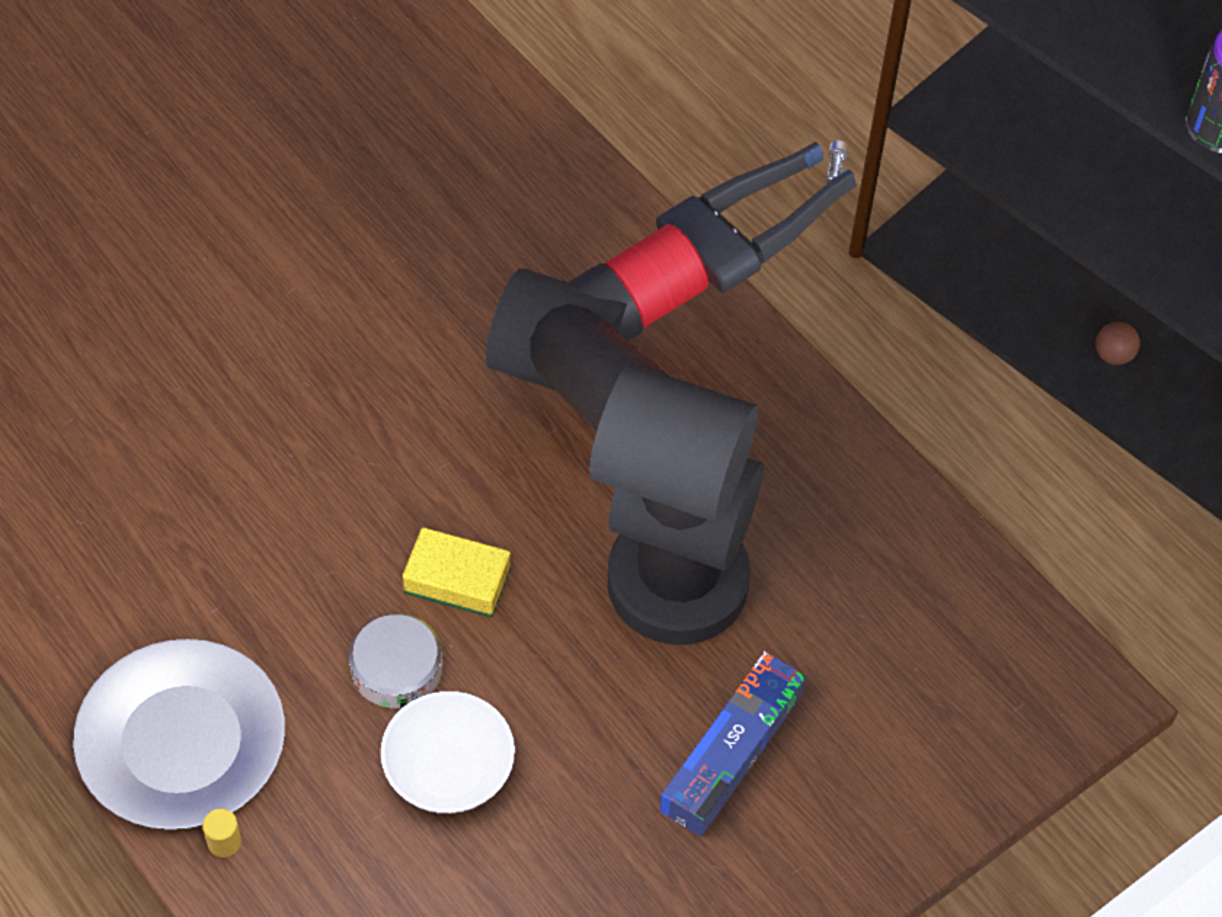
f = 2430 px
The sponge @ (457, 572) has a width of 0.06 m.
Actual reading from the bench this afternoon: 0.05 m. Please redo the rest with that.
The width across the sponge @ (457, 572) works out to 0.05 m.
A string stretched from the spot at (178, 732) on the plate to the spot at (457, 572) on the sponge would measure 0.23 m.
